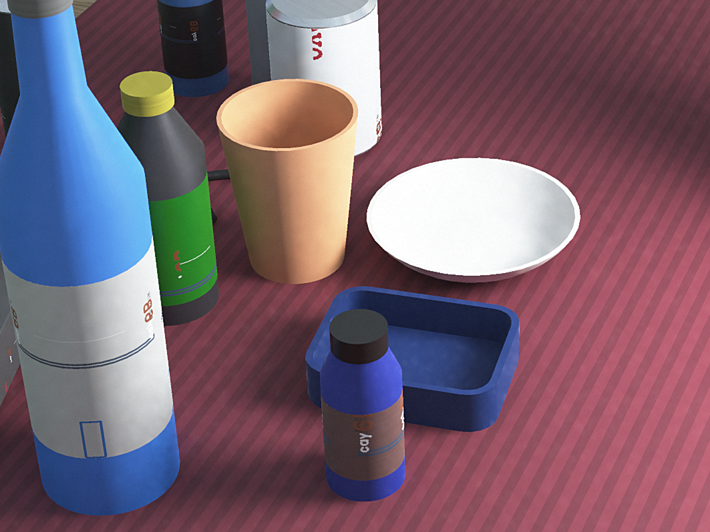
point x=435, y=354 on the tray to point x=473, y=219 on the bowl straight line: 14.3 centimetres
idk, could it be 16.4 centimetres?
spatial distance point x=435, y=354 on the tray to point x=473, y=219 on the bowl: 14.3 centimetres
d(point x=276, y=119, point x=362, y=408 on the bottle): 27.3 centimetres
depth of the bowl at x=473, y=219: 120.8 centimetres
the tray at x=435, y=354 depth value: 109.5 centimetres
